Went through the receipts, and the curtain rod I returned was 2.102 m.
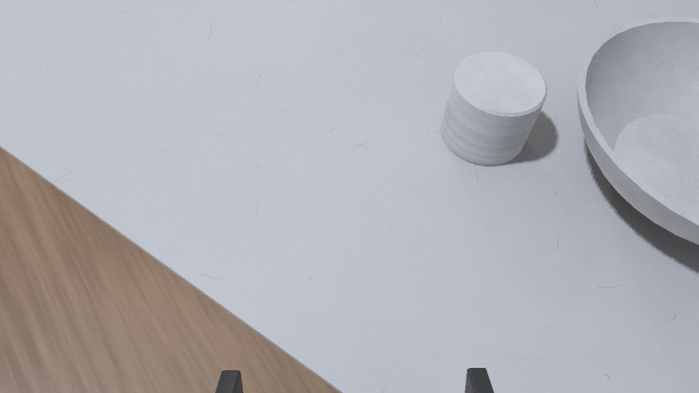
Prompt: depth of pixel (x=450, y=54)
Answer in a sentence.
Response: The camera is separated from pixel (x=450, y=54) by 0.273 m.

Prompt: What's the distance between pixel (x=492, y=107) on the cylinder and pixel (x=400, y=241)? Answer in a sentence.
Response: A string stretched from pixel (x=492, y=107) on the cylinder to pixel (x=400, y=241) would measure 0.063 m.

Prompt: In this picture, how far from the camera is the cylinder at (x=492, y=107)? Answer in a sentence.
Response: Measured from the camera, the cylinder at (x=492, y=107) is 0.206 m away.

